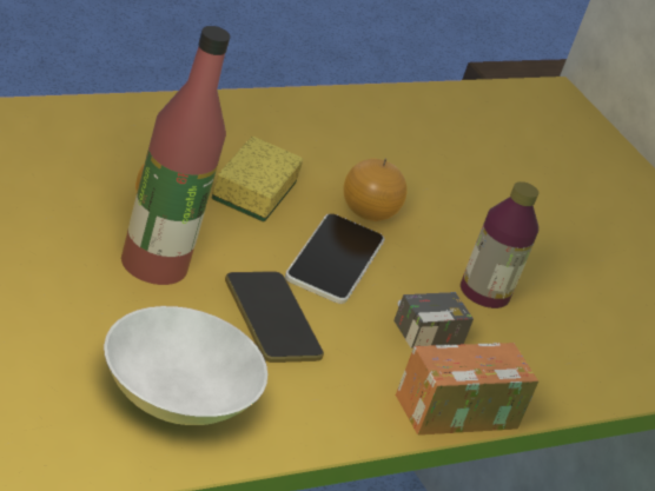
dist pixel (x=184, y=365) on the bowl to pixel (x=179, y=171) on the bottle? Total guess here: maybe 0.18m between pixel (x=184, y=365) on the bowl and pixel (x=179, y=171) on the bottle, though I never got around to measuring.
About 0.2m apart.

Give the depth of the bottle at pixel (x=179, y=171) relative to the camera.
Roughly 1.9m from the viewpoint.

